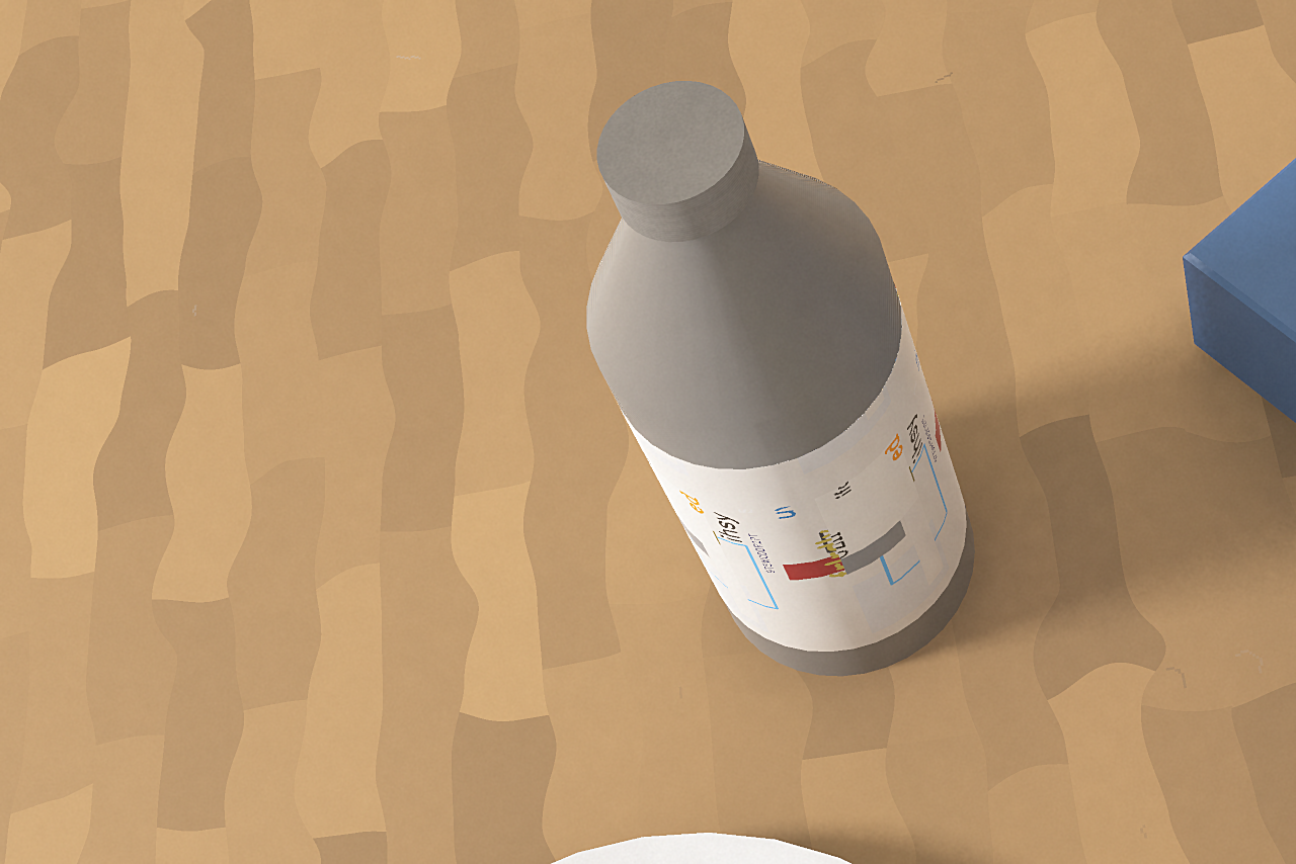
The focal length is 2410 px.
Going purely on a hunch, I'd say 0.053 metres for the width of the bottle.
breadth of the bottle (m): 0.064
